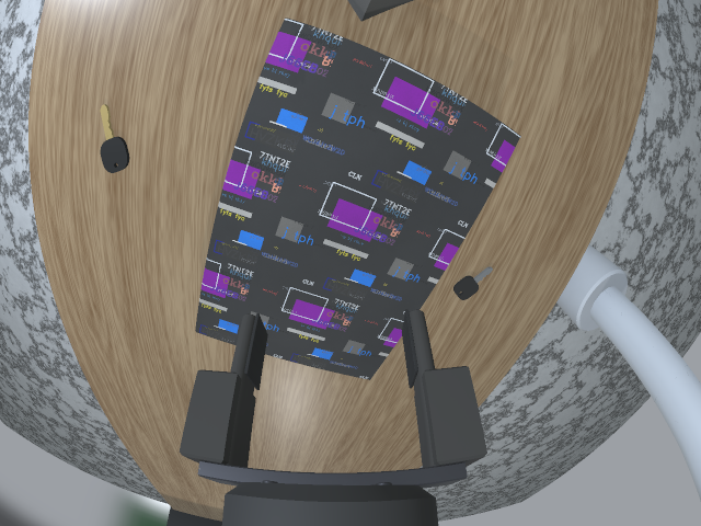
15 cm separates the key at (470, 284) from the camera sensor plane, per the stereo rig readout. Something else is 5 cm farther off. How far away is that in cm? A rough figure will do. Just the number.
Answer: 20
